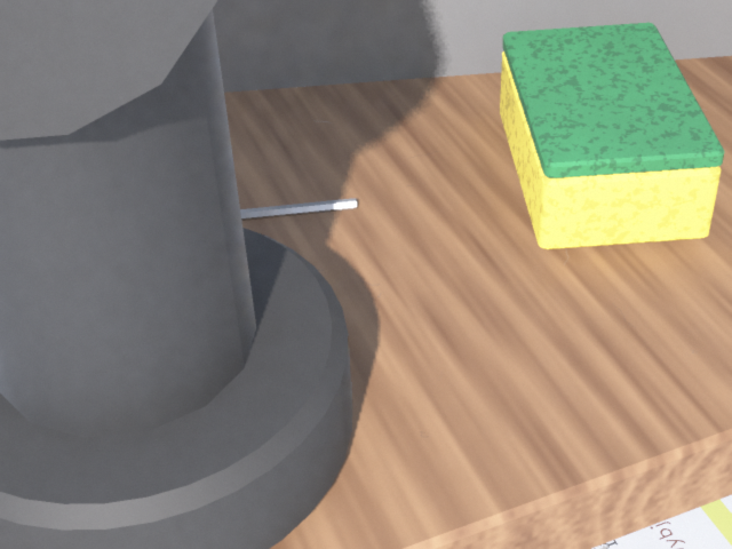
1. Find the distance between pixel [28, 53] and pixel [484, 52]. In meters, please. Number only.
0.288
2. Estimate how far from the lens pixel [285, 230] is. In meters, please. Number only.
0.384
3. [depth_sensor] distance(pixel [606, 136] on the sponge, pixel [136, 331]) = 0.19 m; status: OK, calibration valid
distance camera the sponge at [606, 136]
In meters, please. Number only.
0.388
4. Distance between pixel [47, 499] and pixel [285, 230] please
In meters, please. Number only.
0.165
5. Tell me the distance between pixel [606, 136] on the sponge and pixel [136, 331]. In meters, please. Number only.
0.19
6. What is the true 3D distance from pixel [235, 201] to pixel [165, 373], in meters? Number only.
0.047
